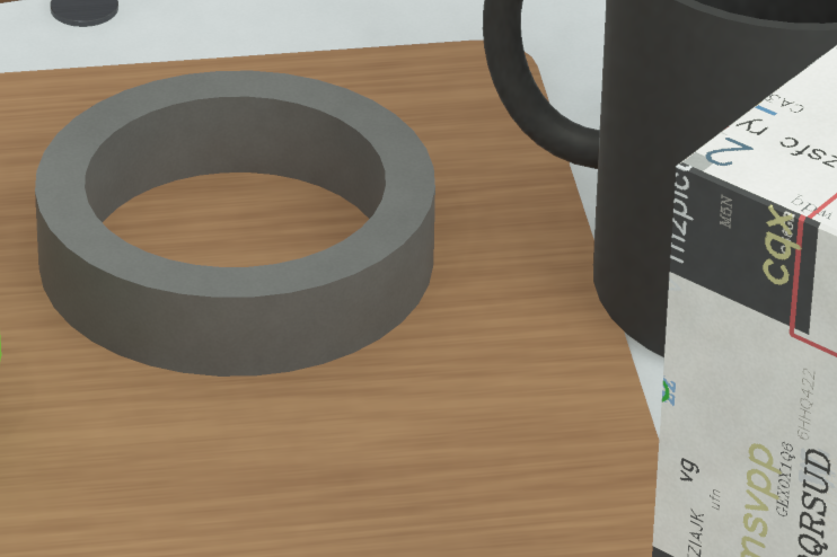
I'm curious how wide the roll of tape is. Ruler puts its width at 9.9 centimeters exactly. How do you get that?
Real size = 9.9 cm (given)
So the width is 9.9 cm.
